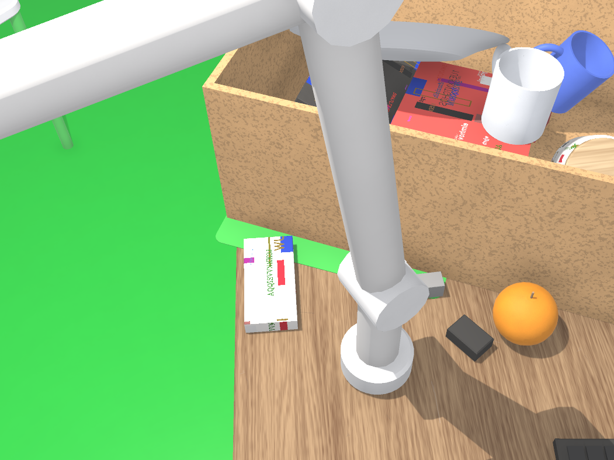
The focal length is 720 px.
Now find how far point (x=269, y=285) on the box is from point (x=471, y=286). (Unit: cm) Point (x=269, y=285) on the box and point (x=471, y=286) are 24.5 cm apart.
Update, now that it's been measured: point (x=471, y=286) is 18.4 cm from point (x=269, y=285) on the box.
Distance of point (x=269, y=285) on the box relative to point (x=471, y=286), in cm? The 3D distance between point (x=269, y=285) on the box and point (x=471, y=286) comes to 18.4 cm.
